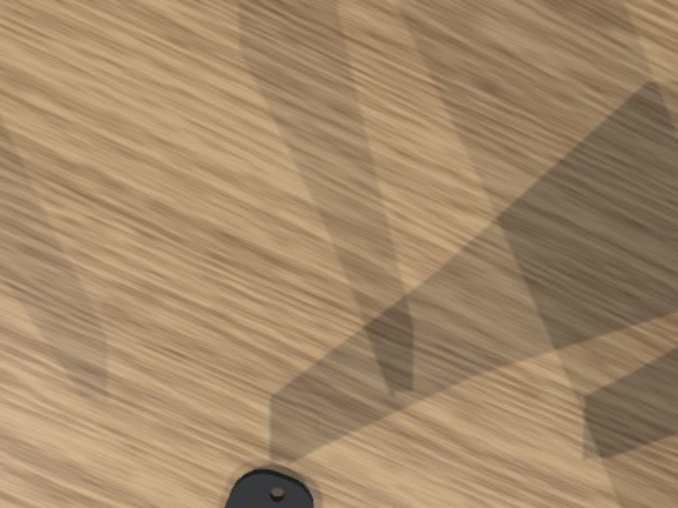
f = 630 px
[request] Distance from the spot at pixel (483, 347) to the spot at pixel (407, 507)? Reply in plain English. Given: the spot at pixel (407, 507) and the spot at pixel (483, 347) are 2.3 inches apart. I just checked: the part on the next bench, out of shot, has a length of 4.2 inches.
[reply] As the crow flies, the spot at pixel (407, 507) to the spot at pixel (483, 347) is 2.3 inches.
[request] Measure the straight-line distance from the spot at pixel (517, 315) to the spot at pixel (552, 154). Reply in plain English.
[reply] Straight-line distance, the spot at pixel (517, 315) to the spot at pixel (552, 154): 2.1 inches.
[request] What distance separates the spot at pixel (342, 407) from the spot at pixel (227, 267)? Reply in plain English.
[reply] The Euclidean distance from the spot at pixel (342, 407) to the spot at pixel (227, 267) measures 2.3 inches.
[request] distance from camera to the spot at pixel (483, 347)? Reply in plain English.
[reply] The range from the camera to the spot at pixel (483, 347) is 8.2 inches.
